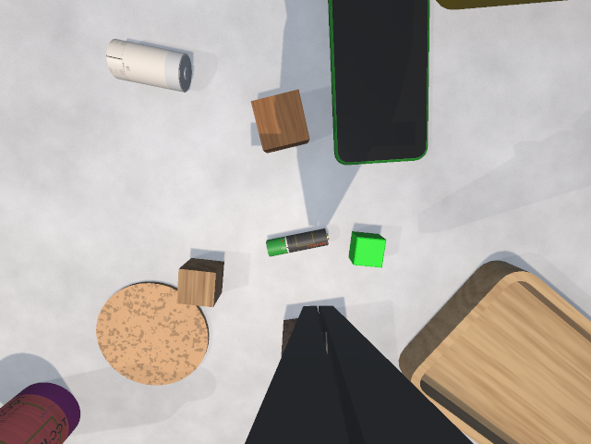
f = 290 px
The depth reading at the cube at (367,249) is 9 inches.
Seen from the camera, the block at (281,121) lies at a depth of 8 inches.
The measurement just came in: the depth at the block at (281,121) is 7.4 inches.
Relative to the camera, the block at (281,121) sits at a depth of 7.4 inches.
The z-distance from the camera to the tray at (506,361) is 9.9 inches.
